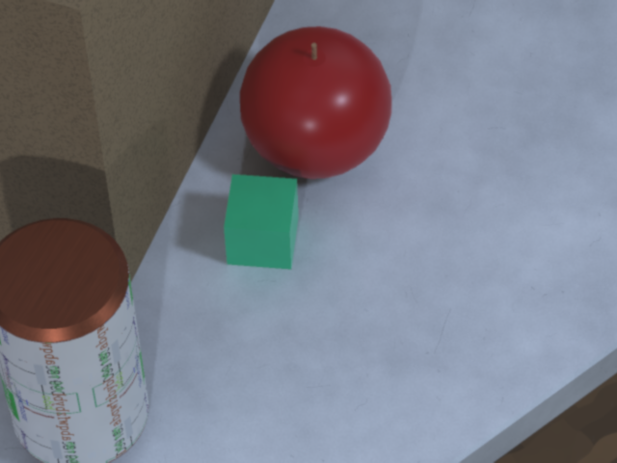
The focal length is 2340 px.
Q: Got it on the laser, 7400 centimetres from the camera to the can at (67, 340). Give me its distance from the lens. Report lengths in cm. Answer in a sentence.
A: That 7400 centimetres doesn't fit this picture. I'd estimate 101.8 centimetres.
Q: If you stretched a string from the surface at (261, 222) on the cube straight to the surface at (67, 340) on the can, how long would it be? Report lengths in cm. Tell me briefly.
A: Approximately 16.8 centimetres.
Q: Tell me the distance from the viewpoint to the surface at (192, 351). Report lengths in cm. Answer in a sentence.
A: It's roughly 115.2 centimetres from the lens.
